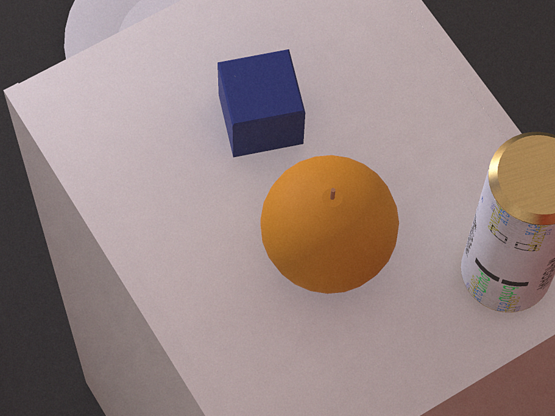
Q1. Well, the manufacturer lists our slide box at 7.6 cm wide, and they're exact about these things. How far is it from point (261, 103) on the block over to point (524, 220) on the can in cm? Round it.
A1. 20

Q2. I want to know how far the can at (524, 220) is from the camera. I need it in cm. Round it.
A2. 86

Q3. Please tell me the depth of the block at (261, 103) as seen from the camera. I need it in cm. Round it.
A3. 98

